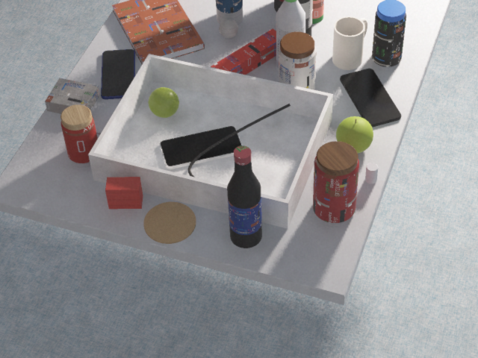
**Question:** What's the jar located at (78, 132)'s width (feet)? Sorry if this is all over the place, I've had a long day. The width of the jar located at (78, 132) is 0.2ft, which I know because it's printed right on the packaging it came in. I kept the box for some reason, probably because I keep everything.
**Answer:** 0.2

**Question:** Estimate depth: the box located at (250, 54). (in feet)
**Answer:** 7

